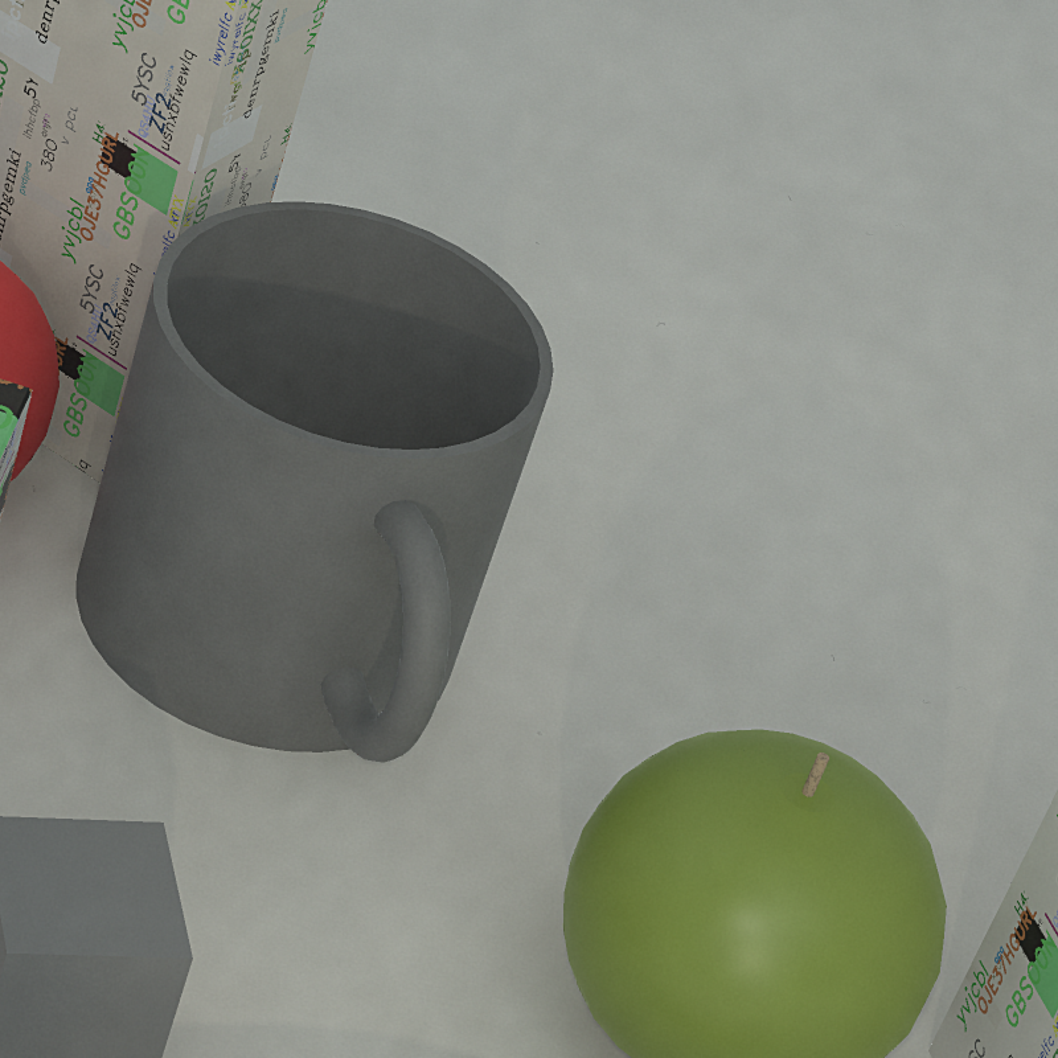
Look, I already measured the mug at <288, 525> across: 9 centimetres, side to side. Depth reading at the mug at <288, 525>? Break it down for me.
Real size: about 9.0 cm (from the question)
Edge pixels: (116, 424), (501, 531)
Apparent size = sqrt((501 - 116)^2 + (531 - 424)^2) = 400 px
Focal length: about 3900 px
Distance = focal length * real size / apparent size = 3900 * 9.0 / 400 = 87.8 cm
